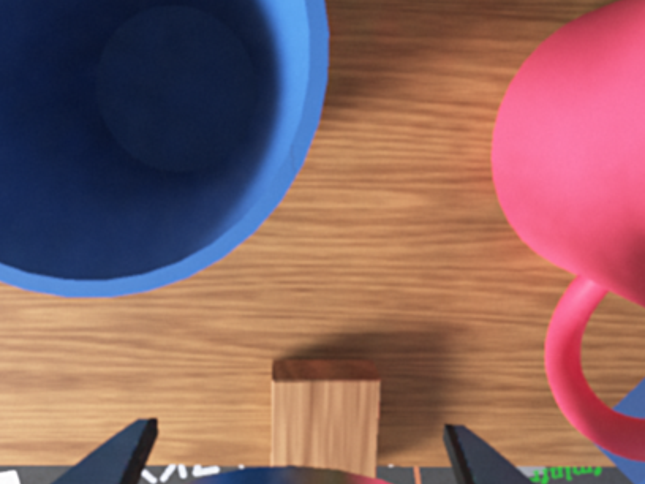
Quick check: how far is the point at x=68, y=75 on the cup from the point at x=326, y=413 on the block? 13 cm.
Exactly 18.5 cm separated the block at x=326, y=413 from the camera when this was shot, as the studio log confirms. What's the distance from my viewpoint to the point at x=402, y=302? 19.9 cm.
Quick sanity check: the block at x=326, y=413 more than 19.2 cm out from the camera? No.
